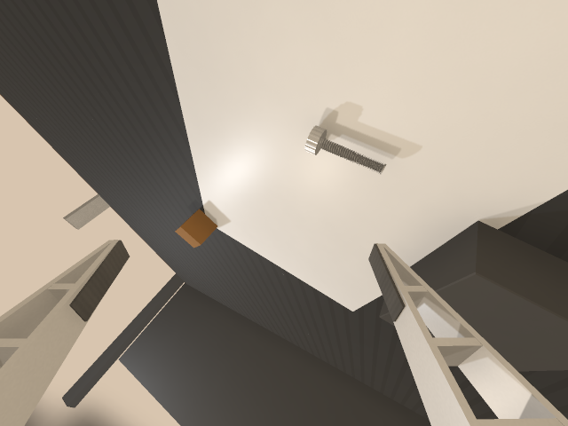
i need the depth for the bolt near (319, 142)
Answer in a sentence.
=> I'd say 16.6 centimetres.
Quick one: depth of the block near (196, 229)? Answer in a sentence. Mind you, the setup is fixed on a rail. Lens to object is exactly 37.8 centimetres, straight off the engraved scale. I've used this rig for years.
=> That's 37.8 centimetres.
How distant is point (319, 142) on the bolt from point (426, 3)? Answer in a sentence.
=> I get 8.4 centimetres.
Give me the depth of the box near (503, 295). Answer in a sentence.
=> That's 13.6 centimetres.
